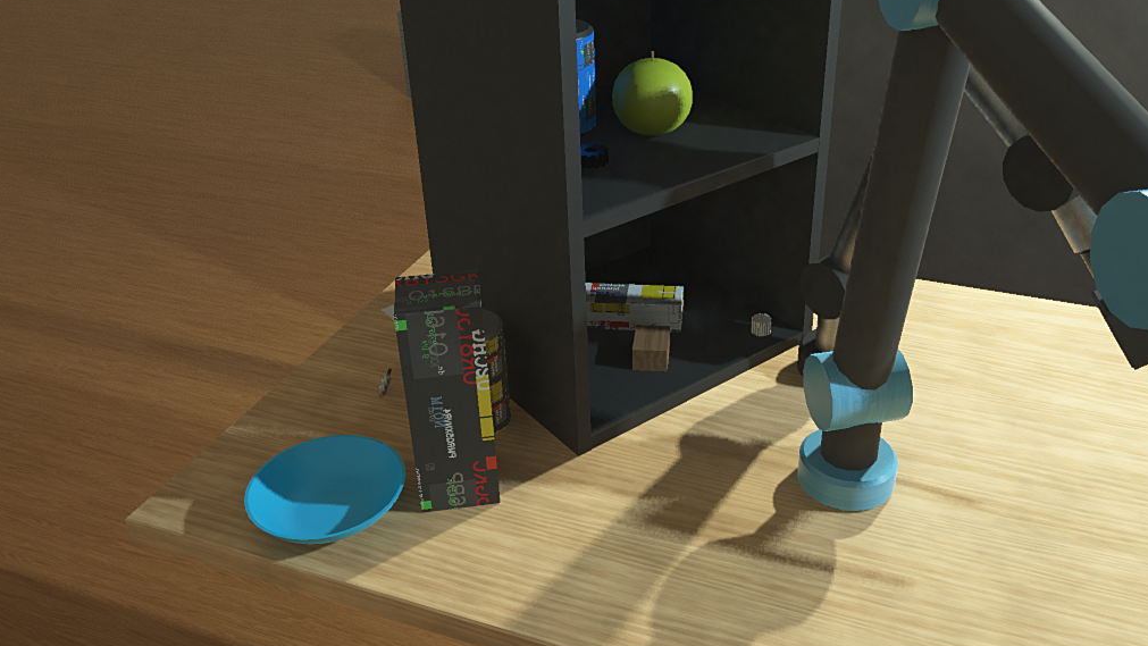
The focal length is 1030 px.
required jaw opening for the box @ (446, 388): 7.1 centimetres
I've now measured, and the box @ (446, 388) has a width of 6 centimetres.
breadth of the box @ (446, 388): 6 centimetres
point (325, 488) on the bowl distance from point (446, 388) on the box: 16 centimetres
